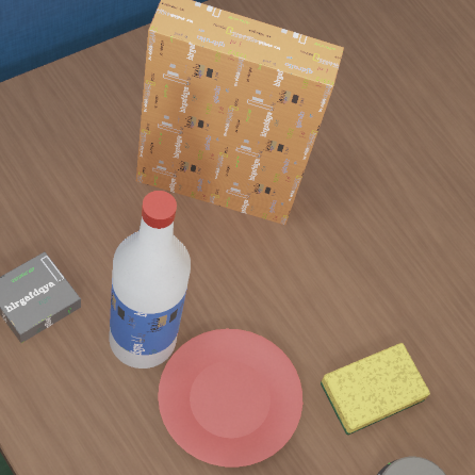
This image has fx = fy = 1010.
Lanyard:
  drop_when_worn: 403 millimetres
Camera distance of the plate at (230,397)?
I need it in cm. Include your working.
Physical span ~ 16.1 cm
Opposite edges: (158, 398), (301, 398)
Span in pixels = 301 - 158 = 143 px
Depth = focal length * physical span / span in pixels = 1010 * 16.1 / 143 = 113.7 cm
